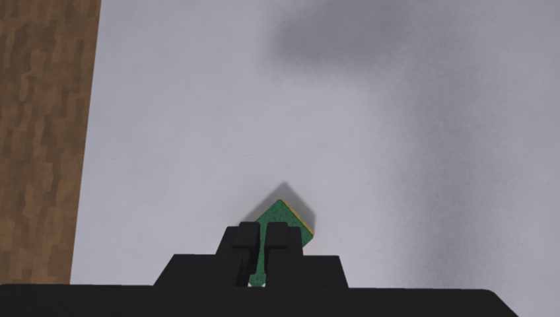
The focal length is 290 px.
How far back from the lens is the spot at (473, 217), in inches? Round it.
13
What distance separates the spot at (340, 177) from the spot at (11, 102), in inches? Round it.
71
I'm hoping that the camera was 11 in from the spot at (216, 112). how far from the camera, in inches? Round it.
16
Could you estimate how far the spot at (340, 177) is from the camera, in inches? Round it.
15
